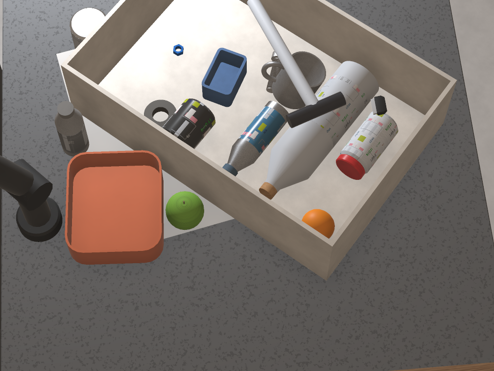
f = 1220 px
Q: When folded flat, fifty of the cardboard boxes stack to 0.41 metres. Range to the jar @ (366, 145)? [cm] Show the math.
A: Real size ≈ 13.8 cm
Endpoints: (344, 174), (389, 116)
Size in pixels = √((389 - 344)² + (174 - 116)²) = 73 px
Distance = focal length × real size / size in pixels = 1220 × 13.8 / 73 = 230.6 cm
